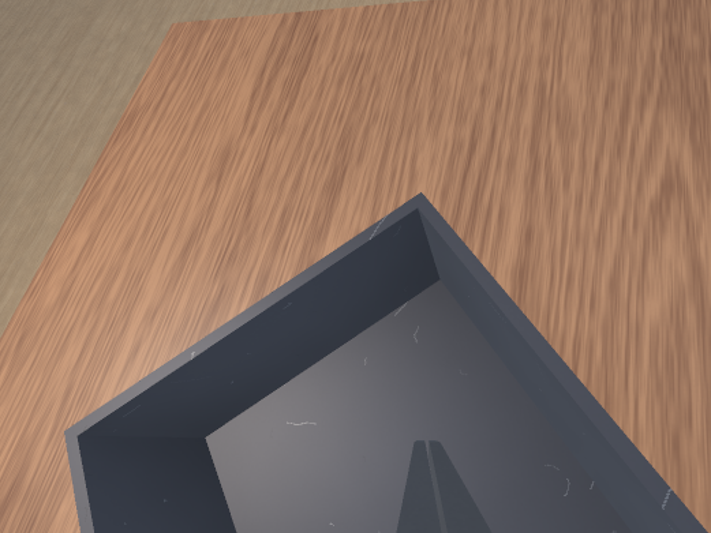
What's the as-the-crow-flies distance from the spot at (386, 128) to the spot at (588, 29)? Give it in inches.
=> ~3.6 inches
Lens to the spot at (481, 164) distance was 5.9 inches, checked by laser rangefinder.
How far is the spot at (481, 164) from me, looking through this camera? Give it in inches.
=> You said it's 5.9 inches.
